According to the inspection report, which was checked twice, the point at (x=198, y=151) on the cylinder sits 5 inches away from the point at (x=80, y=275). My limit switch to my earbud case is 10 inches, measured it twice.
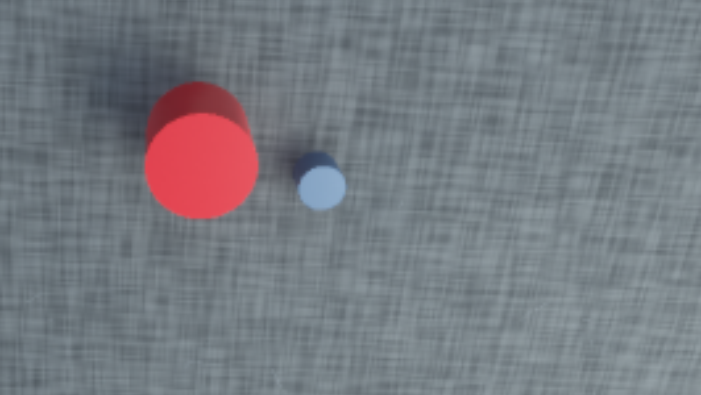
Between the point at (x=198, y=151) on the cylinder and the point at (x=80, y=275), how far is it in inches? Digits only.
5
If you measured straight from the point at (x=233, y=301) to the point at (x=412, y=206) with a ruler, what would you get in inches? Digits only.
5
